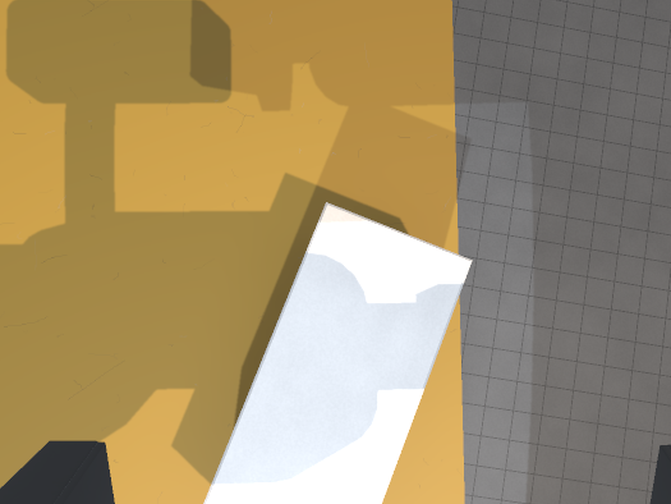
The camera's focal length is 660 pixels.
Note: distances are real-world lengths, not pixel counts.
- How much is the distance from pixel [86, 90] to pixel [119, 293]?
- 89 mm.
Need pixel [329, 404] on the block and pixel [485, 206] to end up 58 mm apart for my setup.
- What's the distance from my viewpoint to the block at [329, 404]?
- 201 mm.
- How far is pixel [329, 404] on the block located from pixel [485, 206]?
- 130 mm.
